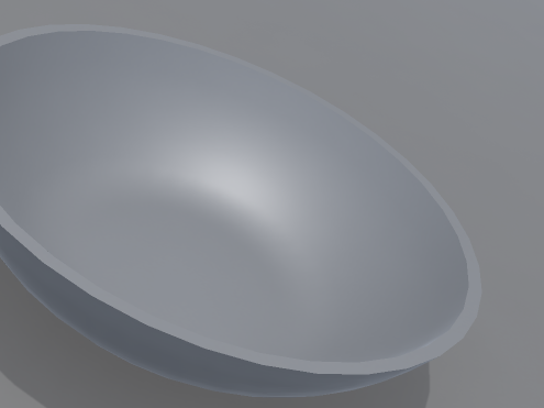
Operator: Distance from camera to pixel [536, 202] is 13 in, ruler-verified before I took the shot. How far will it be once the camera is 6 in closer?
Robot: 7 in
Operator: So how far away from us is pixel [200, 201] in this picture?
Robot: 10 in
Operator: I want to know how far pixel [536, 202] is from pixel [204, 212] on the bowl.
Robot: 5 in
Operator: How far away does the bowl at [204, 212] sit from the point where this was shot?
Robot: 10 in
